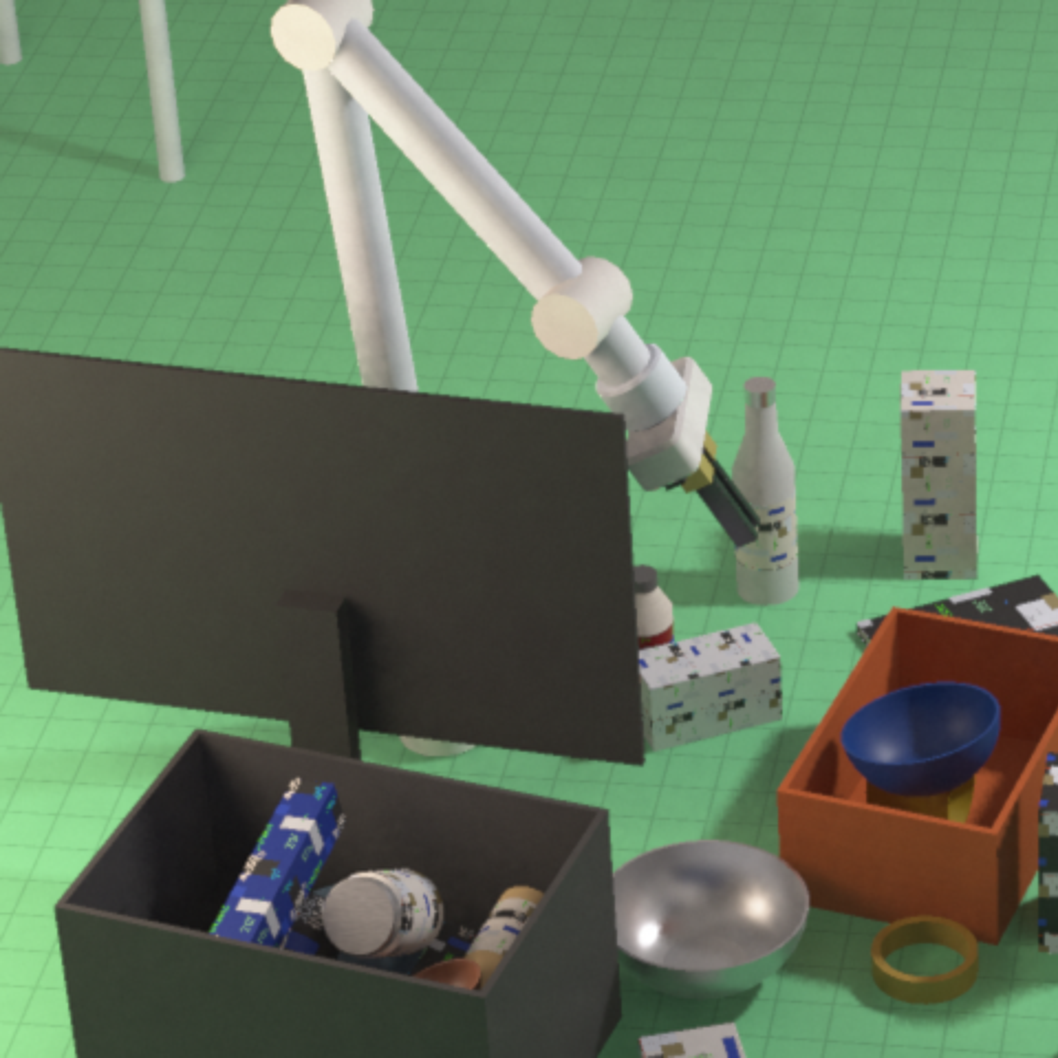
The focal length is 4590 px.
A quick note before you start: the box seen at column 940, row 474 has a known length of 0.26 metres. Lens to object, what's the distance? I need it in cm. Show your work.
Real span ≈ 26.0 cm (given)
Opposite edges: (937, 371), (937, 578)
Span in the image = 578 - 371 = 207 px
Depth = focal length · real span / span in the image = 4590 · 26.0 / 207 = 576.5 cm
